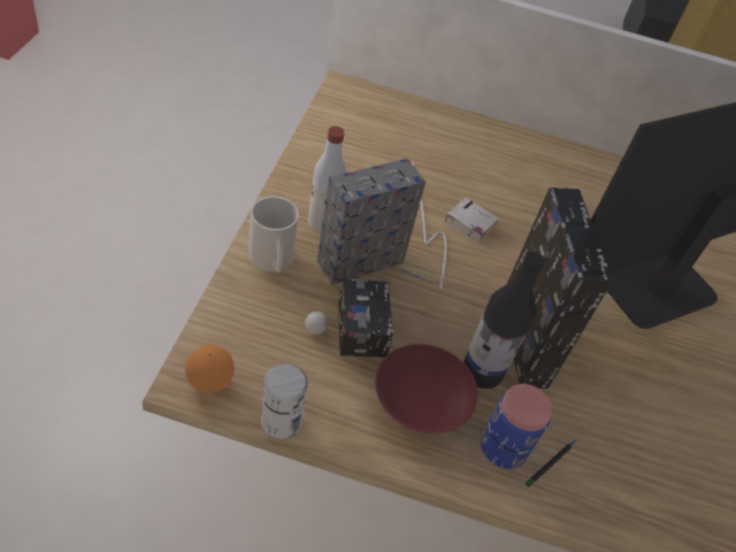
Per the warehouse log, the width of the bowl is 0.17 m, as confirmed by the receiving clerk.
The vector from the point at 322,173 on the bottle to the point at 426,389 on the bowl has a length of 0.44 m.
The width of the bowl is 0.17 m.
